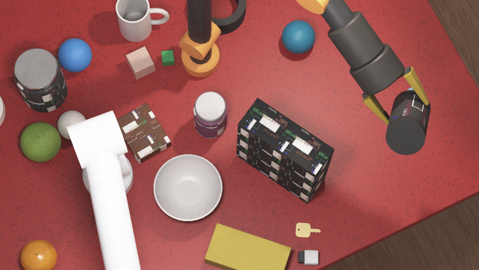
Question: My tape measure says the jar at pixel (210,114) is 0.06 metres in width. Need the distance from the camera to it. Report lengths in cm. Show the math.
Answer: True span: about 6.0 cm (from the question)
Opposite edges: (193, 114), (227, 114)
Span in pixels = 227 - 193 = 34 px
Focal length: about 1200 px
Depth = focal length * true span / span in pixels = 1200 * 6.0 / 34 = 211.8 cm
